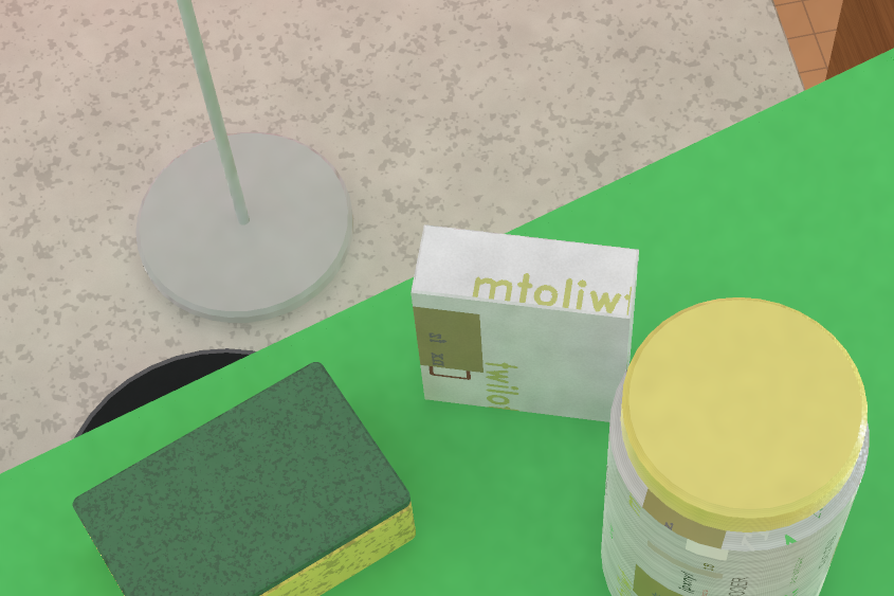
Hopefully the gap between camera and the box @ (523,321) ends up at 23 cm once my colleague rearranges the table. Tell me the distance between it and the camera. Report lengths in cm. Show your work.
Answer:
Real size ~ 7.5 cm
Edges: (414, 311), (630, 336)
Apparent size = sqrt((630 - 414)**2 + (336 - 311)**2) = 217 px
Focal length ~ 1870 px
Depth = focal length * real size / apparent size = 1870 * 7.5 / 217 = 64.6 cm
